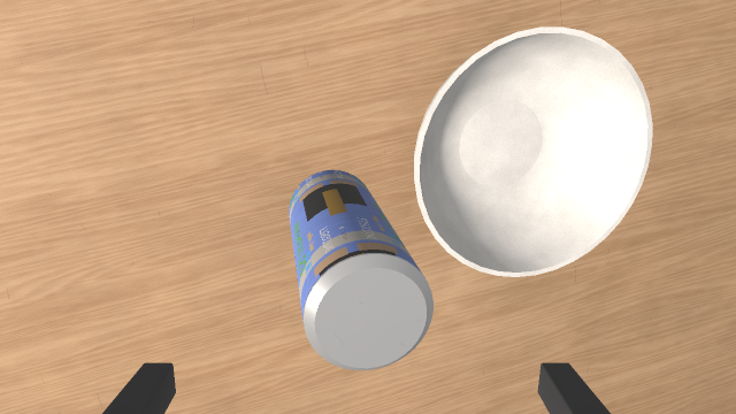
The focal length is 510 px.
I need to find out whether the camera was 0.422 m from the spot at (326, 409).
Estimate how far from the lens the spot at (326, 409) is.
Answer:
about 0.377 m
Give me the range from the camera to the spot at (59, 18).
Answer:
about 0.265 m
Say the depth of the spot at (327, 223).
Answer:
about 0.235 m
